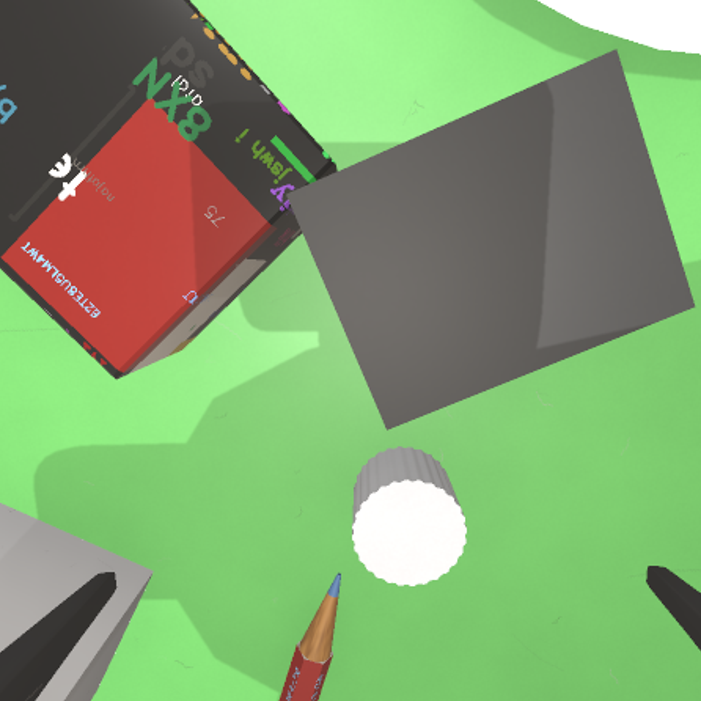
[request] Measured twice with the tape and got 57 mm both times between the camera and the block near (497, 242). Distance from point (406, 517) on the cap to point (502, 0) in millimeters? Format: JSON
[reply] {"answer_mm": 98}
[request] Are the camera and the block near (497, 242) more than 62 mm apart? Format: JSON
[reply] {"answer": false}
